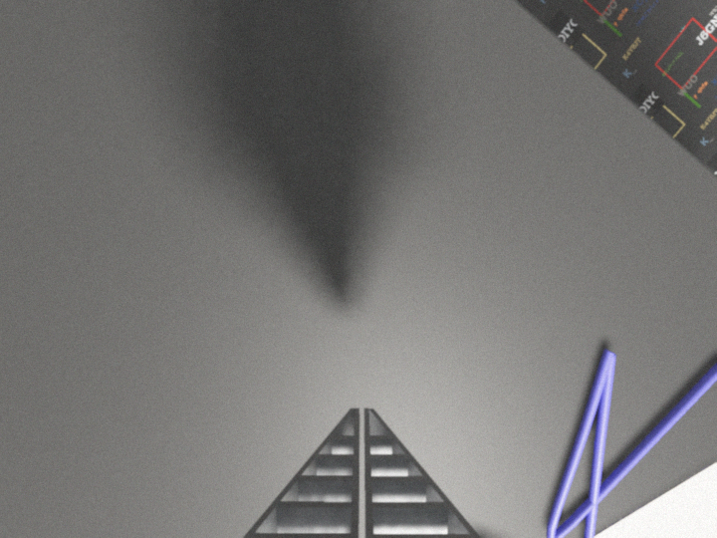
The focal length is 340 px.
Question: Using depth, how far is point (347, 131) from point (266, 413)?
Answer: 13.2 cm

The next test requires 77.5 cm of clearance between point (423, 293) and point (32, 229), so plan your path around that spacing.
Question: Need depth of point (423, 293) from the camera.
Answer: 14.9 cm

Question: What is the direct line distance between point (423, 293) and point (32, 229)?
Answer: 16.6 cm

